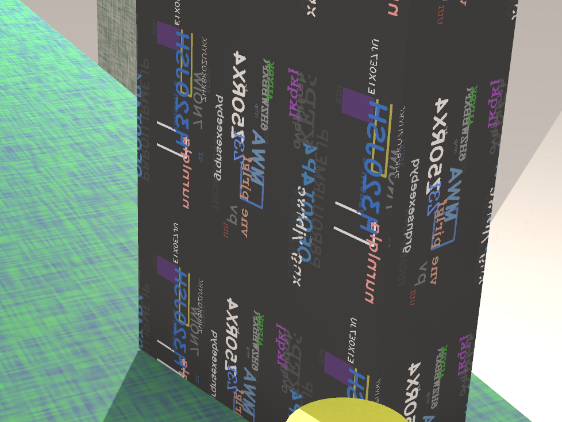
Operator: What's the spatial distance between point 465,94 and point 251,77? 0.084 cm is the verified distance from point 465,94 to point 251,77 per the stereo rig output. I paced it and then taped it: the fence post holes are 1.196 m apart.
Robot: It looks closer to 0.084 m, so I'd double-check that 0.084 cm.
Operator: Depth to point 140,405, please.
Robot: 0.518 m.
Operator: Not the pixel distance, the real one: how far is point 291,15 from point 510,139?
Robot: 2.854 m.
